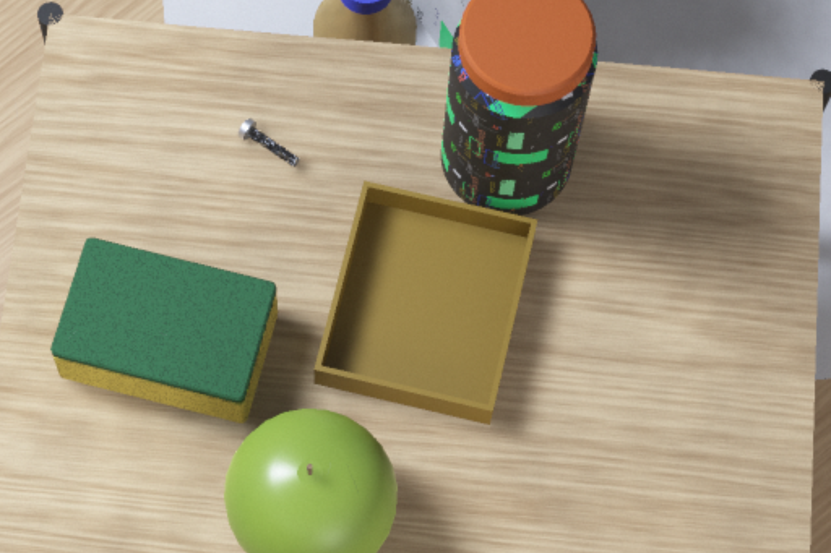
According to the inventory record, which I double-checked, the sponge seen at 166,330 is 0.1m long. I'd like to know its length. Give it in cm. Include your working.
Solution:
Real span = 10.0 cm (from the question)
There's nothing to calculate: the length is 10.0 cm.
